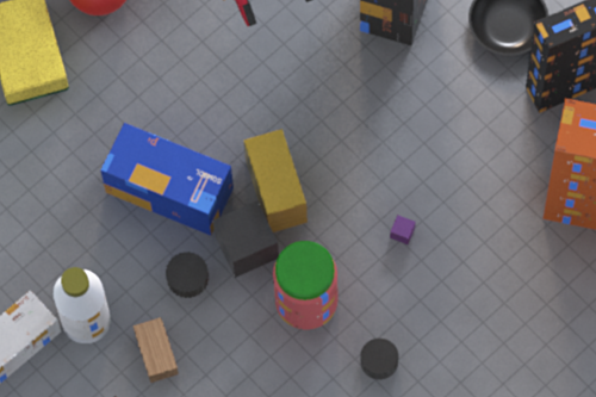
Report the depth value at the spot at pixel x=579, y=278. The depth is 3.32m.
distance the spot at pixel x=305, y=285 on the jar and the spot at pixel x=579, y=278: Estimated: 0.33m.
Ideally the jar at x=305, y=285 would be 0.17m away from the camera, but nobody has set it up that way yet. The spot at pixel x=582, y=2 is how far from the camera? The depth is 3.23m.
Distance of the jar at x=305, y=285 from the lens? Roughly 3.2m.
